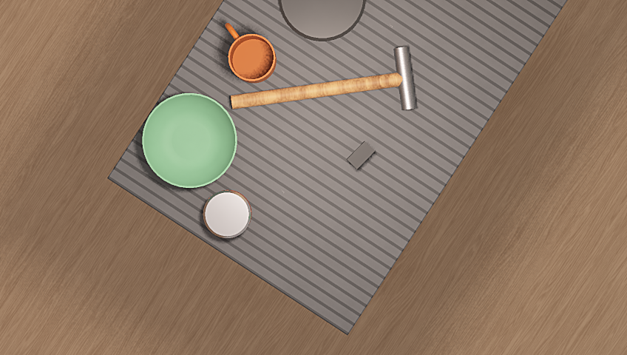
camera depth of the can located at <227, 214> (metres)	2.85
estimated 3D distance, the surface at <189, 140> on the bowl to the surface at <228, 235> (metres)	0.19
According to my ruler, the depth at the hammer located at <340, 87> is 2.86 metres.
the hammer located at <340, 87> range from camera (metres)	2.86
